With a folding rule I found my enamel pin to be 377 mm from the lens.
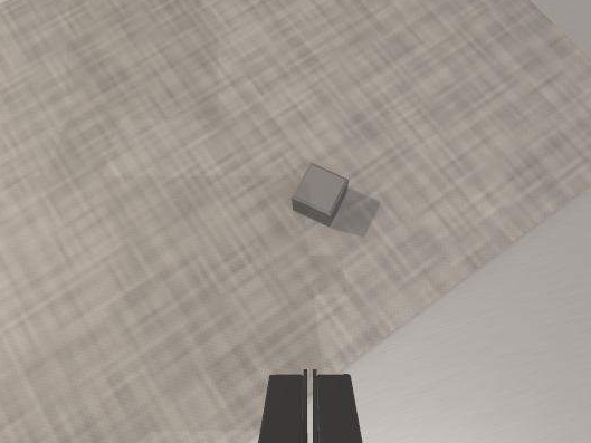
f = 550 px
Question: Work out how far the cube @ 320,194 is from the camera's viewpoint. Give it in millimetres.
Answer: about 236 mm

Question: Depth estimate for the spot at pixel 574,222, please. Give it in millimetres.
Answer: about 249 mm

